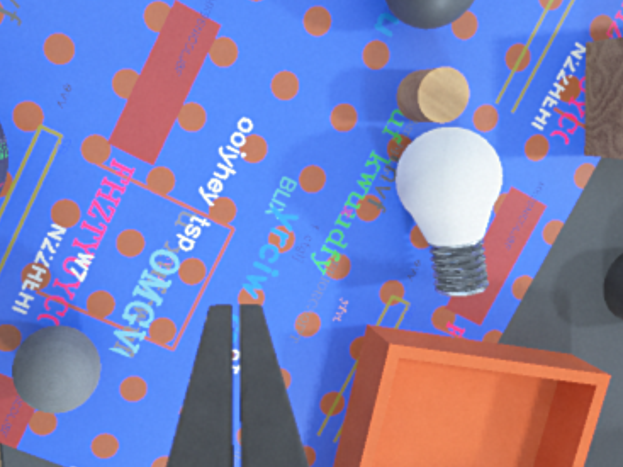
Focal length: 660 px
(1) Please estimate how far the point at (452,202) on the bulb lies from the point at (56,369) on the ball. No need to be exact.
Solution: 7 inches
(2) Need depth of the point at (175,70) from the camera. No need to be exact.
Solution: 12 inches
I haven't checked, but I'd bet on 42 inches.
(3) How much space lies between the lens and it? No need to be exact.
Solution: 12 inches
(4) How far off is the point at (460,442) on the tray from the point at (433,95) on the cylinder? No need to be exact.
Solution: 8 inches
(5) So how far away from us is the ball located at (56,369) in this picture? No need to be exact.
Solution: 11 inches
